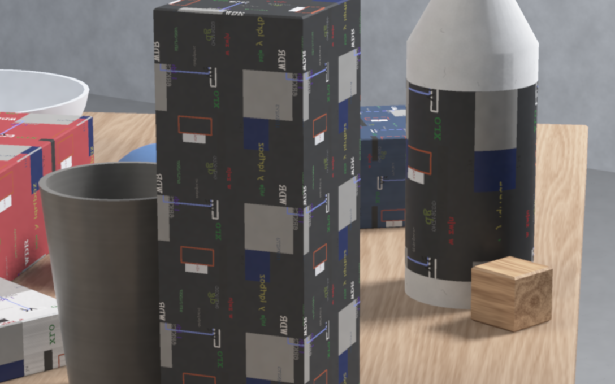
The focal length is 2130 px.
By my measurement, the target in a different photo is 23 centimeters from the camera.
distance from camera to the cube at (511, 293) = 108 centimeters
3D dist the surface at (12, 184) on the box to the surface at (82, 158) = 11 centimeters
